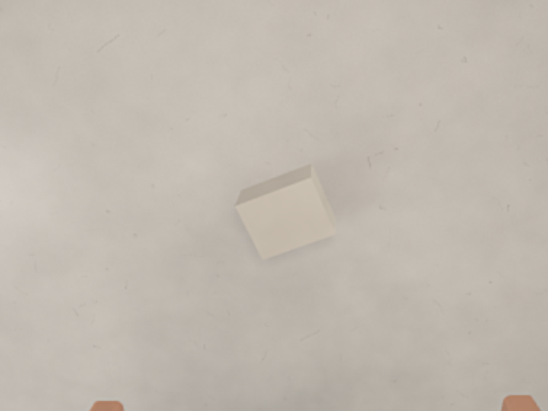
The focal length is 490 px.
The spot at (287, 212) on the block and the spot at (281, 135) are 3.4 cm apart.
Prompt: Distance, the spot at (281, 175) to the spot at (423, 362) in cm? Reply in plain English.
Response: Straight-line distance, the spot at (281, 175) to the spot at (423, 362): 12.9 cm.

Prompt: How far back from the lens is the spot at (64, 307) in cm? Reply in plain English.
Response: The camera sees the spot at (64, 307) at a depth of 26.3 cm.

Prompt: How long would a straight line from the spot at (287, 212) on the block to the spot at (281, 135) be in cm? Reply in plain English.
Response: Taking depth into account, the spot at (287, 212) on the block and the spot at (281, 135) are 3.4 cm apart.

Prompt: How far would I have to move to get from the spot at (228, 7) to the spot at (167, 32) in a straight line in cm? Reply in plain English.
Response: Measured point to point, the spot at (228, 7) and the spot at (167, 32) are 2.7 cm apart.

